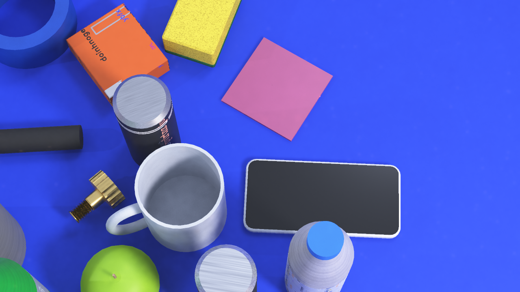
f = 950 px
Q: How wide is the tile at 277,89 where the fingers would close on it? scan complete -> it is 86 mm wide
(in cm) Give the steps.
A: True size = 8.6 cm (your figure)
There's nothing to calculate: the width is 8.6 cm.
